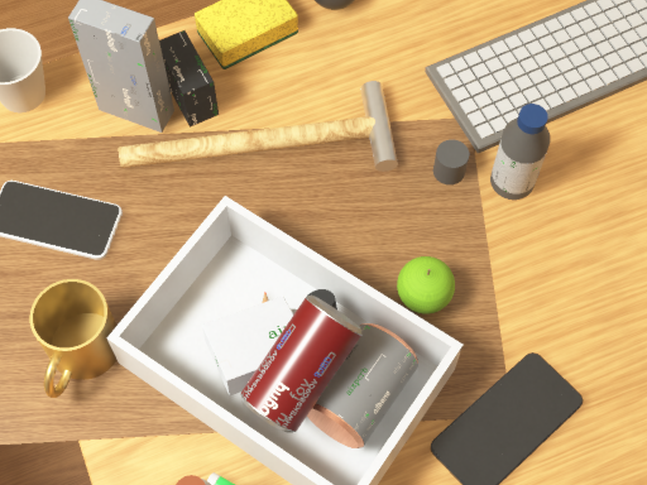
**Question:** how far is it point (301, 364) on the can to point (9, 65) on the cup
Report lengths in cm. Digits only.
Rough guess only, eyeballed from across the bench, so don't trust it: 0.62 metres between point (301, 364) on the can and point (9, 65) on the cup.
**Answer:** 56.3

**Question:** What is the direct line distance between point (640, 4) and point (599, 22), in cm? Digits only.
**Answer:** 6

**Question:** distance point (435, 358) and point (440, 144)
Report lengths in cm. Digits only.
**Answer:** 25.2

